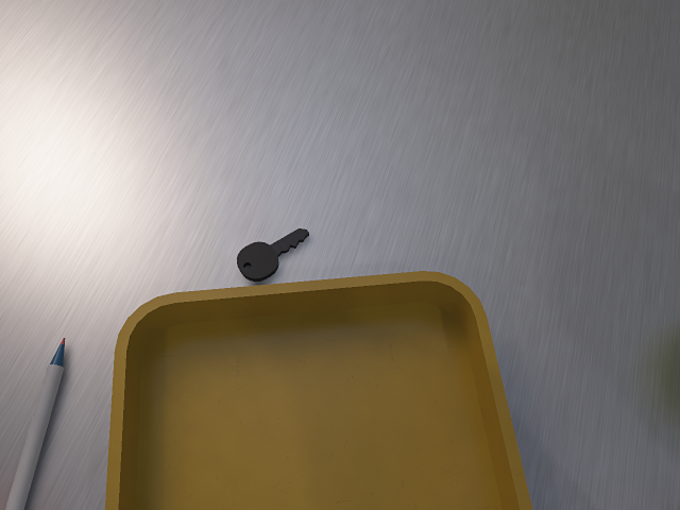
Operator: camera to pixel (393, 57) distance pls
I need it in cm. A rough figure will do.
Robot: ~40 centimeters.
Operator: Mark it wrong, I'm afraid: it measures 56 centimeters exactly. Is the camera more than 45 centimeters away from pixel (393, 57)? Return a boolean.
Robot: True
